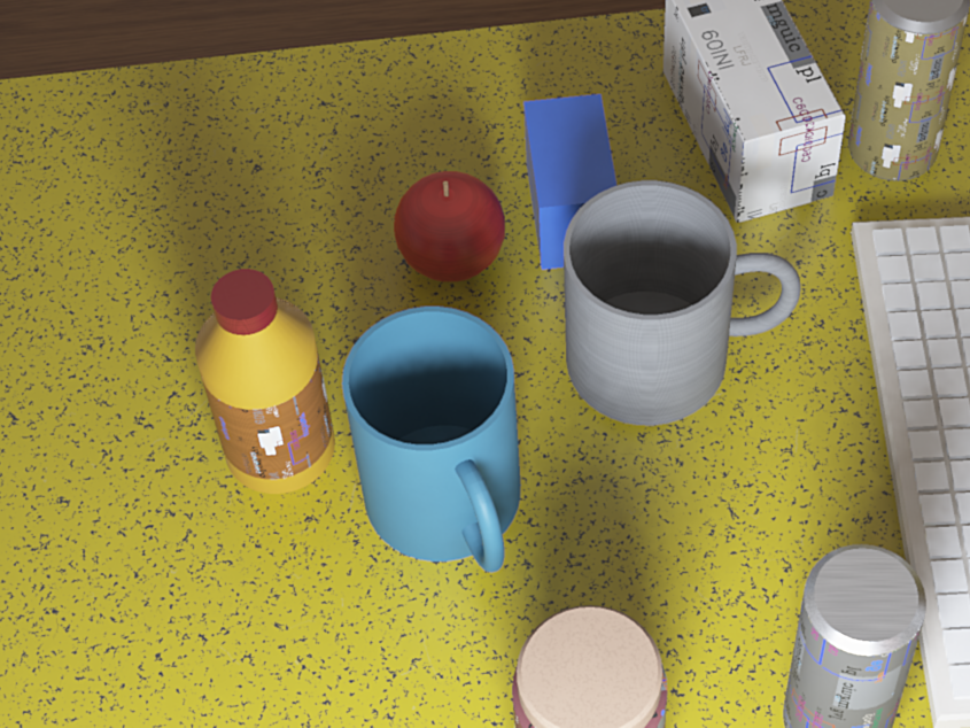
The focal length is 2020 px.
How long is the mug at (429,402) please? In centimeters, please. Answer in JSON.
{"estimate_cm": 13.3}

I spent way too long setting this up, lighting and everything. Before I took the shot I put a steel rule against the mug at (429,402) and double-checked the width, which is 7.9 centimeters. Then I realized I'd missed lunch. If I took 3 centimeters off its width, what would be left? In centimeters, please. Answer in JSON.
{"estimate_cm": 4.9}

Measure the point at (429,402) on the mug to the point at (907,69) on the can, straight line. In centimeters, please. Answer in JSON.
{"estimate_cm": 31.6}

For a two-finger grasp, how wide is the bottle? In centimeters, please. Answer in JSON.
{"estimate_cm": 5.7}

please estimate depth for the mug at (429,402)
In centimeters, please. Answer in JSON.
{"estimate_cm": 106.3}

